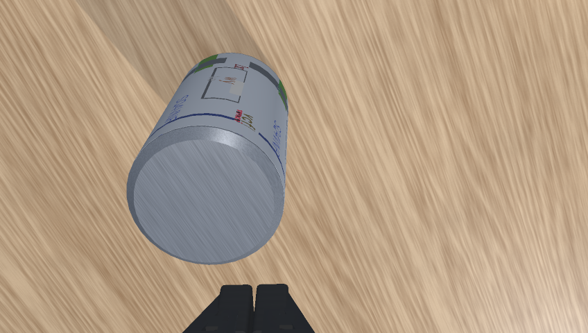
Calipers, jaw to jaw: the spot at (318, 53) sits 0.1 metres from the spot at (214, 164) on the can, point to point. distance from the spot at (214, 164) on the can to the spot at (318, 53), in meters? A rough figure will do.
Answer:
0.1 metres.
